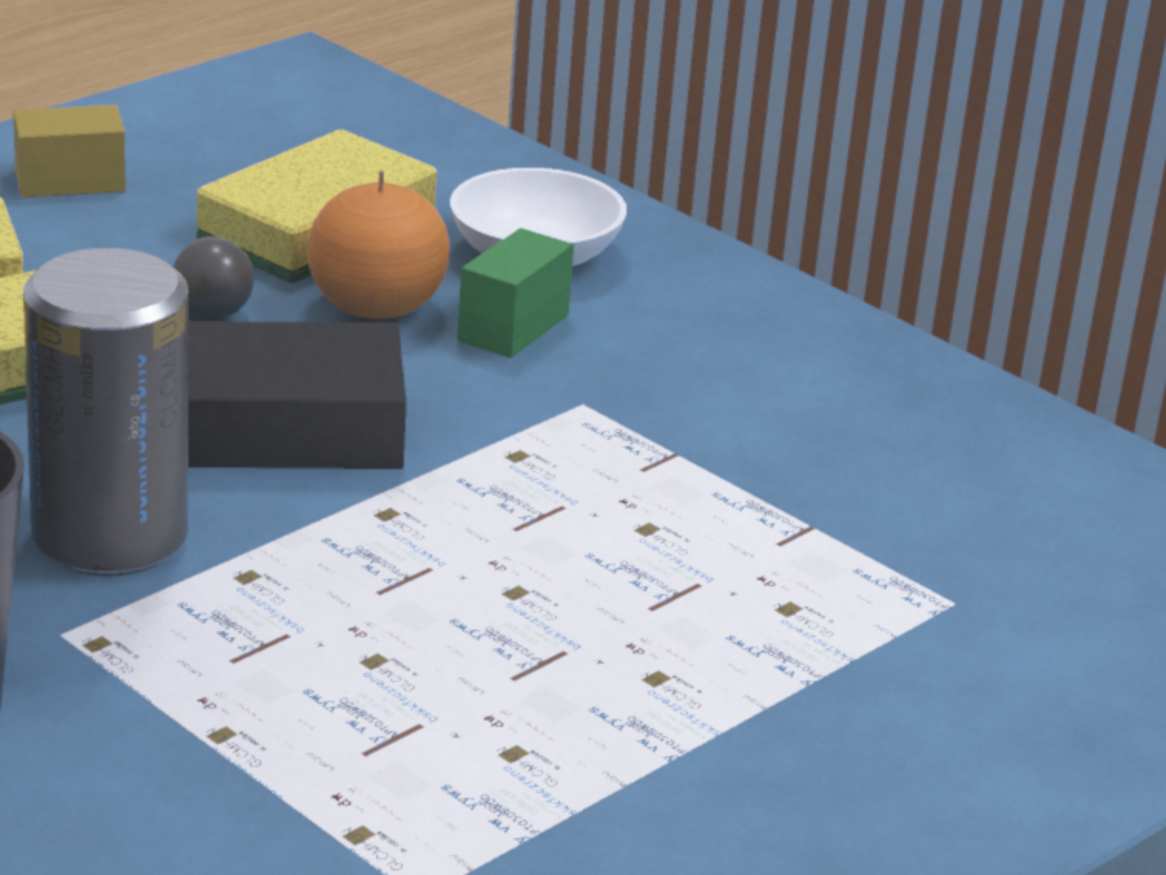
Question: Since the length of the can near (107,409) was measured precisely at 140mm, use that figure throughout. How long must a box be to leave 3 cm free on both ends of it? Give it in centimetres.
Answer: 20 cm.

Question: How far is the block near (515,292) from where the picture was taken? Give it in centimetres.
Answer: ~137.8 cm.

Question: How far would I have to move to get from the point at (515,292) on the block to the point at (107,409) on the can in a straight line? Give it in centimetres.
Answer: ~28.3 cm.

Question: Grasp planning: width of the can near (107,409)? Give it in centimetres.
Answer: ~6.8 cm.

